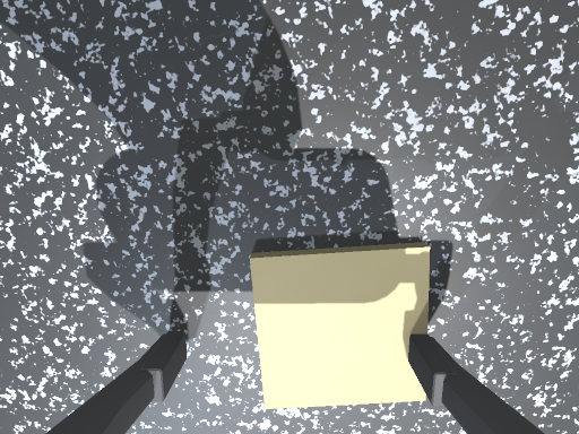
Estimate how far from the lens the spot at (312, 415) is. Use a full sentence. Measured from the camera, the spot at (312, 415) is 158 millimetres away.
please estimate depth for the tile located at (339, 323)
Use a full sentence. The depth of the tile located at (339, 323) is 140 millimetres.
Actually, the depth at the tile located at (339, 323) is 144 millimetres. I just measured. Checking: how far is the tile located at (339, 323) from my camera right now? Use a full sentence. The distance from the camera to the tile located at (339, 323) is 144 millimetres.
